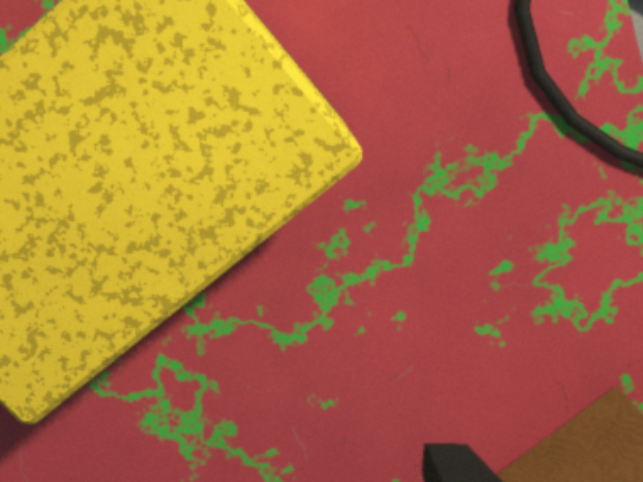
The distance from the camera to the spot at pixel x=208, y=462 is 25.9 cm.
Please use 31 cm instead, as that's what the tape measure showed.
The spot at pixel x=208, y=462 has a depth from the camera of 31 cm.
